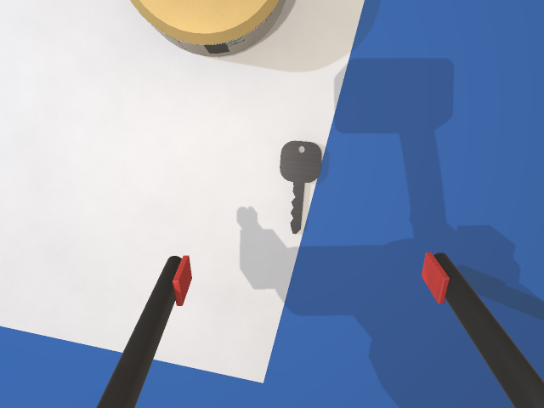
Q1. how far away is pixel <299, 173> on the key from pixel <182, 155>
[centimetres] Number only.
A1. 7.2

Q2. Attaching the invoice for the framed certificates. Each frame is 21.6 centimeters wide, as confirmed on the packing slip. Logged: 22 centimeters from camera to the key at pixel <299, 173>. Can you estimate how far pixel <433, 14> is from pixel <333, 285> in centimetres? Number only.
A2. 17

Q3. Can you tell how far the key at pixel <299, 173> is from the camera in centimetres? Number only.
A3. 22

